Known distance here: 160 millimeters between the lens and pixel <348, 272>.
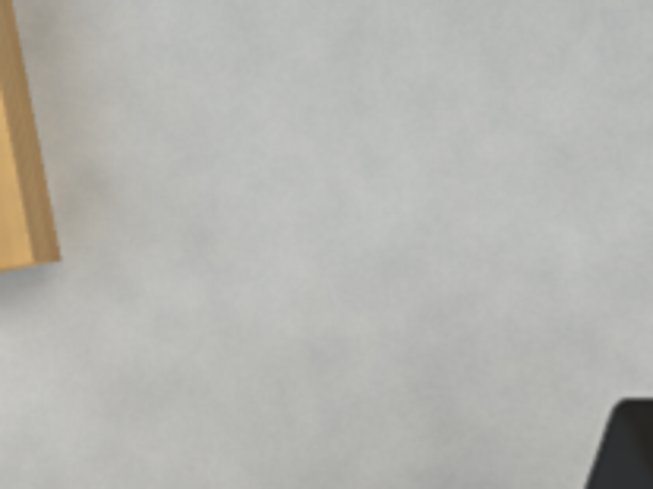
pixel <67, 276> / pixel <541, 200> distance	69 millimeters
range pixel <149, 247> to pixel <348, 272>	29 millimeters
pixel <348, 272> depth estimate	160 millimeters
